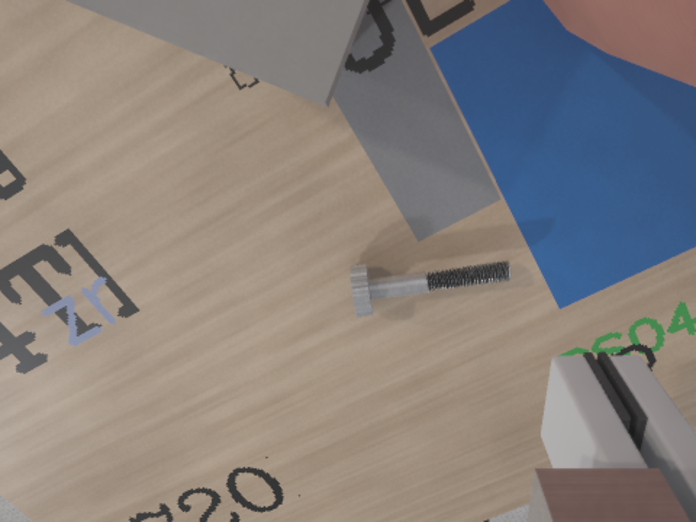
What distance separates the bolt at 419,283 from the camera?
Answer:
about 162 mm
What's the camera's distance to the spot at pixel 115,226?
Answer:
about 166 mm
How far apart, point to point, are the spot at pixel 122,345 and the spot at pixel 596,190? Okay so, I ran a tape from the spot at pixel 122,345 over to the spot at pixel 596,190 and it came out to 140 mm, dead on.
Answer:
140 mm
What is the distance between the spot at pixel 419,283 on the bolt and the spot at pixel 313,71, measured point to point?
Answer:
about 74 mm
